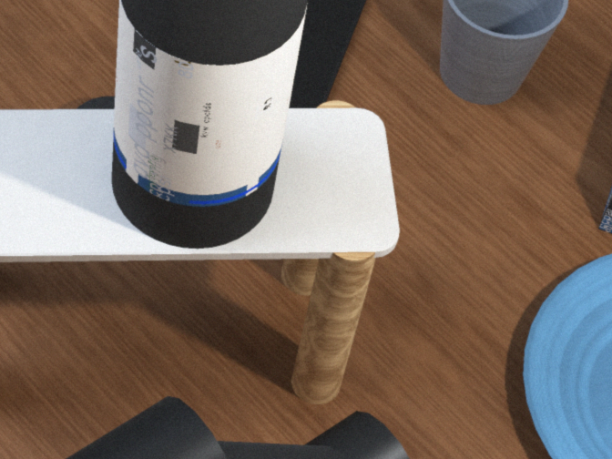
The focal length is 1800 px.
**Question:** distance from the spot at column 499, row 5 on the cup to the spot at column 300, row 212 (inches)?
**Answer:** 13

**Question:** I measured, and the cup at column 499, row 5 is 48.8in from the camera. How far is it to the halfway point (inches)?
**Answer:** 24.4

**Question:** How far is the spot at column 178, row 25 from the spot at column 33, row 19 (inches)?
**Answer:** 17.9

